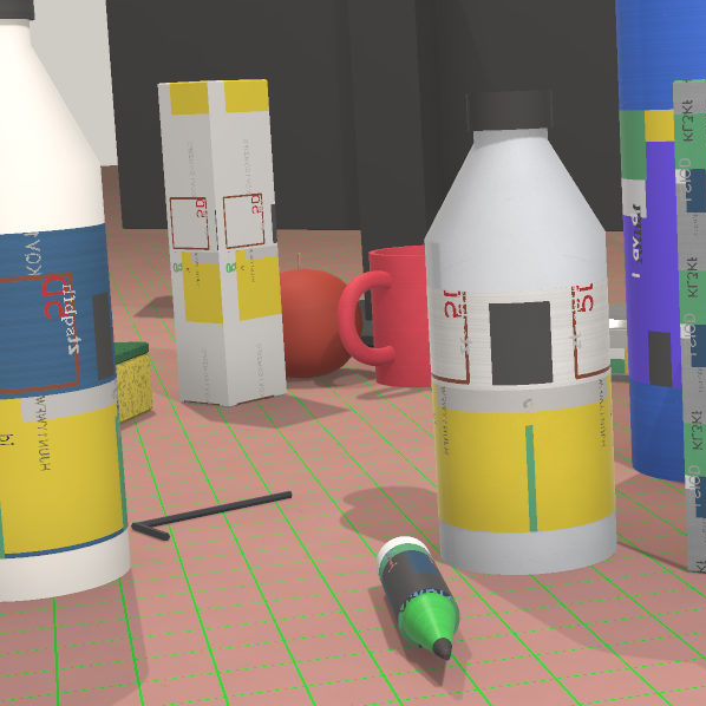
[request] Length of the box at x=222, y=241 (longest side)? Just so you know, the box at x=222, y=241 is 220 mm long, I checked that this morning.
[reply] 220 mm
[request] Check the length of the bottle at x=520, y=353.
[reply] 207 mm
